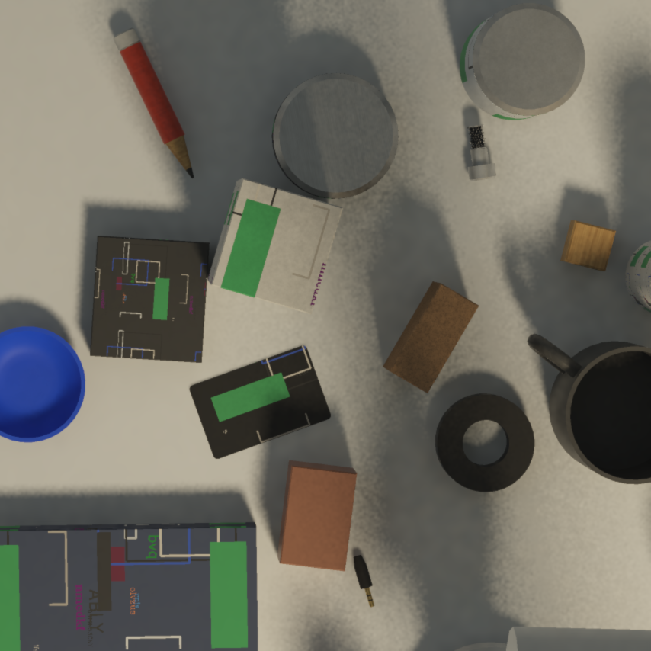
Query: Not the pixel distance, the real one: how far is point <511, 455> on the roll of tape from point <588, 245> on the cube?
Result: ~0.5 ft.
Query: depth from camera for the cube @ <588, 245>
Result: ~7.8 ft.
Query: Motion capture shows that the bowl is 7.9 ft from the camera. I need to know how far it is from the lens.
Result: 7.9 ft.
